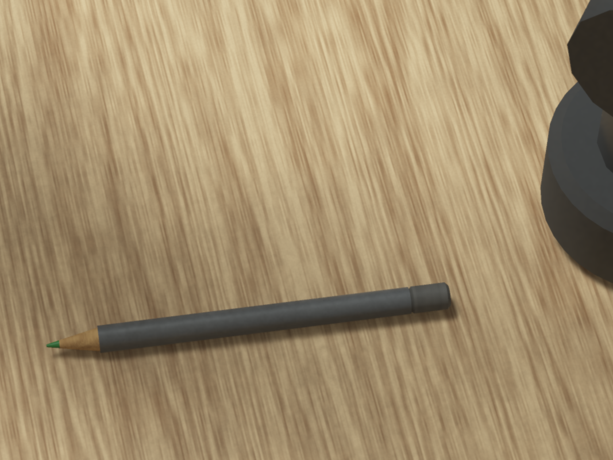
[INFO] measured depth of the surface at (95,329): 804 mm.
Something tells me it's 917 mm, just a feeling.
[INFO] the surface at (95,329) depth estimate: 804 mm.
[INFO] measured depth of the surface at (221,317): 806 mm.
